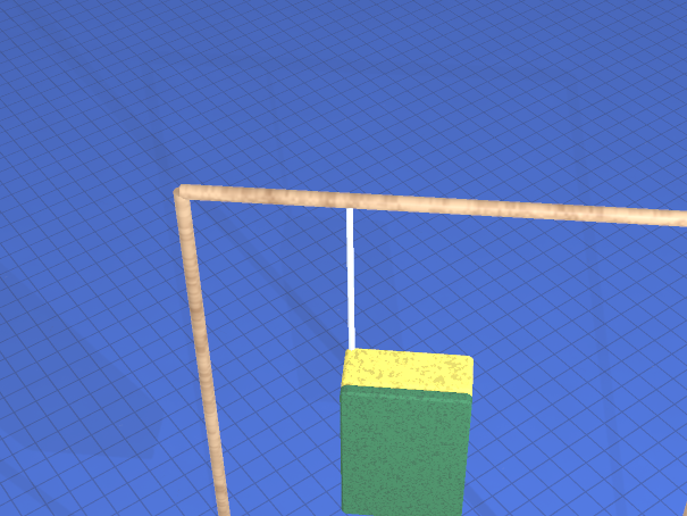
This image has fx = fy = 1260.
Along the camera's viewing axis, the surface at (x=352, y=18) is 128.3 cm out.
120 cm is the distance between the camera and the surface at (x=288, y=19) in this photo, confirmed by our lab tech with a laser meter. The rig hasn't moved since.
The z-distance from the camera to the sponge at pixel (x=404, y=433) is 53.1 cm.
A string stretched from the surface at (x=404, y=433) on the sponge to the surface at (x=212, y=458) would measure 11 cm.
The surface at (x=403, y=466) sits 54.7 cm from the camera.
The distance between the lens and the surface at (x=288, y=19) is 120 cm.
